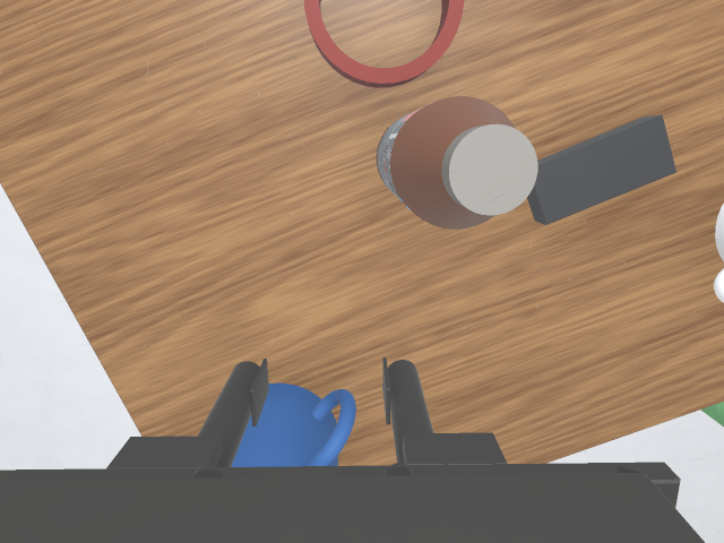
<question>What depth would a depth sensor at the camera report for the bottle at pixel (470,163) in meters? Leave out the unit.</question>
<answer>0.17</answer>
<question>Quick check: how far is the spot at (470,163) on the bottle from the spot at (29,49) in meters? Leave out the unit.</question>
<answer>0.3</answer>
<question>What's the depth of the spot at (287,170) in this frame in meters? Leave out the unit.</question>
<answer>0.34</answer>
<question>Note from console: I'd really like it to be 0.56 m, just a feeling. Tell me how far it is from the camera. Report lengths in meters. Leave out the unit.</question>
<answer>0.34</answer>
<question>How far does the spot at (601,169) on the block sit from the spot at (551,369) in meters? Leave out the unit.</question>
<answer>0.15</answer>
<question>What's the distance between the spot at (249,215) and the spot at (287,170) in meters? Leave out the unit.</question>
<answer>0.04</answer>
